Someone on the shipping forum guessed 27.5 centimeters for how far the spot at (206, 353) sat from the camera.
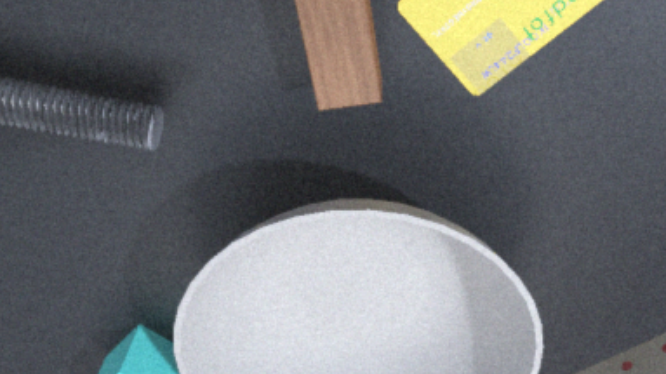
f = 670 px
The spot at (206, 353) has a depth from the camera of 33 centimeters.
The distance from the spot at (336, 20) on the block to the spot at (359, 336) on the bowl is 18.6 centimeters.
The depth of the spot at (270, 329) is 35.8 centimeters.
